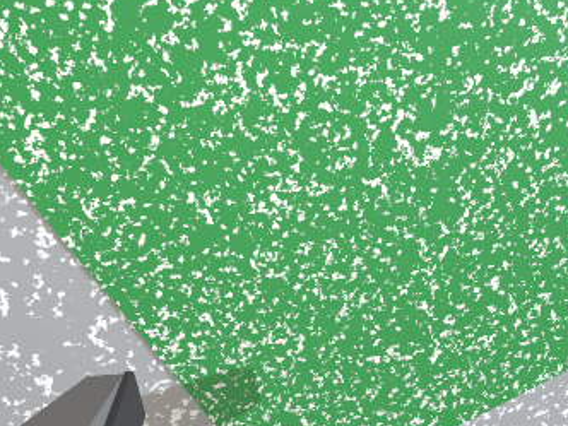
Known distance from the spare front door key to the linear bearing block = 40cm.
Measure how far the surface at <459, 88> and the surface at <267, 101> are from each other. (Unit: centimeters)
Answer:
4cm
